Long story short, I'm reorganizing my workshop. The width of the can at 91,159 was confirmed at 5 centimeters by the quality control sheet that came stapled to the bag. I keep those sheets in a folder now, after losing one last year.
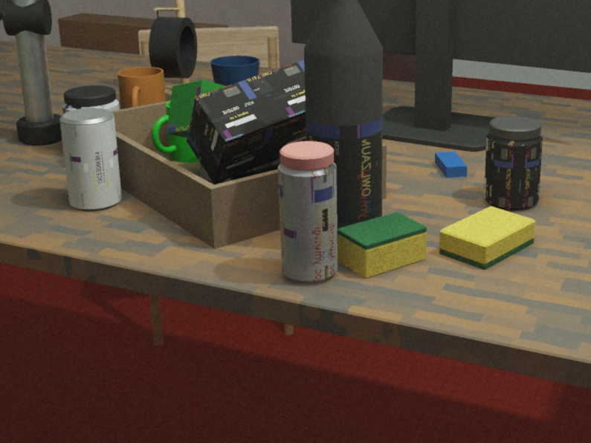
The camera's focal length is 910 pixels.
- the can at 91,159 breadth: 5 centimeters.
